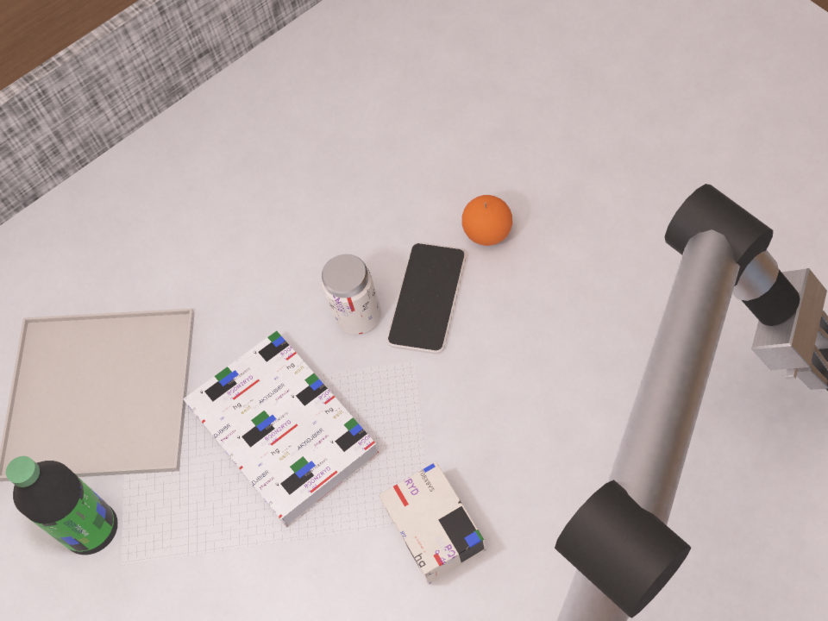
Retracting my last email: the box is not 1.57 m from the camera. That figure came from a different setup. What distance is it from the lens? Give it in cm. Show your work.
Physical size ≈ 11.9 cm
Edge pixels: (407, 477), (458, 565)
Size in pixels = √((458 − 407)² + (565 − 477)²) = 102 px
Focal length ≈ 1160 px
Depth = focal length × physical size ÷ size in pixels = 1160 × 11.9 ÷ 102 = 135.3 cm
